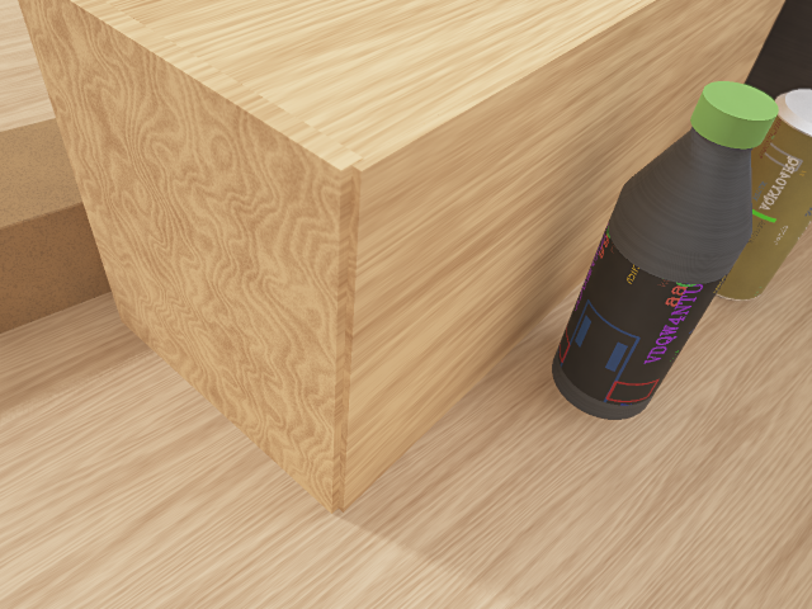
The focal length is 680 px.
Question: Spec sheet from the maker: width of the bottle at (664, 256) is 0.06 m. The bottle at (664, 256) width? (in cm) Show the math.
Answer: Physical span ~ 6.0 cm (as stated)
So the width is 6.0 cm.
